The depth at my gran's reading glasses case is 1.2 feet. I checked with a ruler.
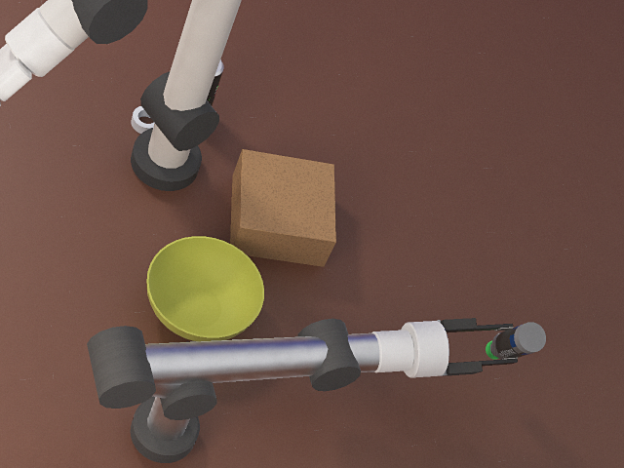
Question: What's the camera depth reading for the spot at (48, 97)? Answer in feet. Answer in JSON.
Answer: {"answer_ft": 6.9}

